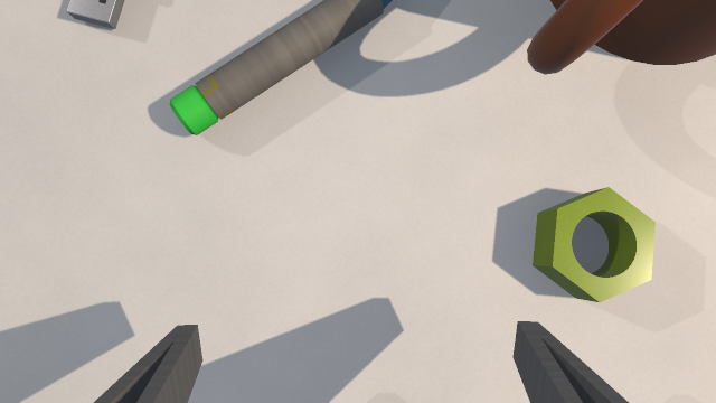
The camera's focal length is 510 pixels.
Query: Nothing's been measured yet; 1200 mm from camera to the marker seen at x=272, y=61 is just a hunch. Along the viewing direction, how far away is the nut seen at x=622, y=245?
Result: 137 mm or so.
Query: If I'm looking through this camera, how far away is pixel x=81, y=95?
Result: Around 143 mm.
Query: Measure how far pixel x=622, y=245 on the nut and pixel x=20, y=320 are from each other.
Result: About 162 mm apart.
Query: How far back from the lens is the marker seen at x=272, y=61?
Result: The marker seen at x=272, y=61 sits about 135 mm away.
